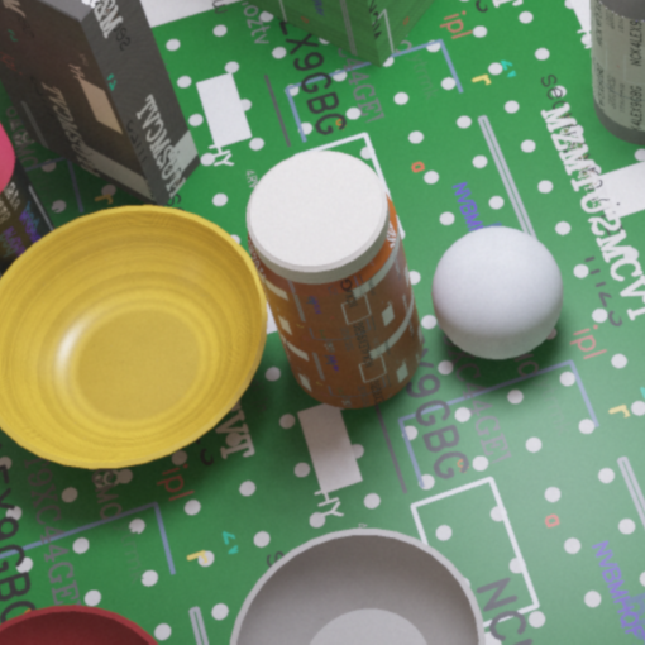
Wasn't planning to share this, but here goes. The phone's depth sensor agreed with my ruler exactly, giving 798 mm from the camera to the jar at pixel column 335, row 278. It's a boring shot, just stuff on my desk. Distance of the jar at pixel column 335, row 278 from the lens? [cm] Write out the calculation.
Depth = 79.8 cm (your figure)
So the depth is 79.8 cm.
